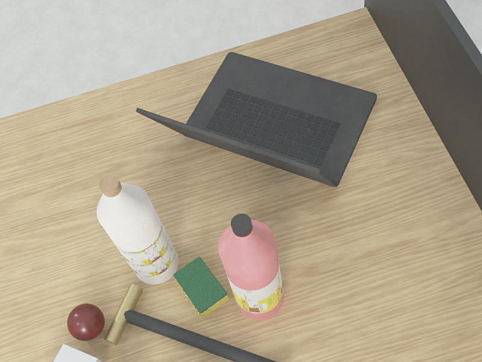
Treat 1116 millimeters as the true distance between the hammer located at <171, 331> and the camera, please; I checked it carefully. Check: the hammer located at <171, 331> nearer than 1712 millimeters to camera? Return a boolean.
True

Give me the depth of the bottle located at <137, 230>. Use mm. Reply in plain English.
The z-distance from the camera to the bottle located at <137, 230> is 1001 millimeters.

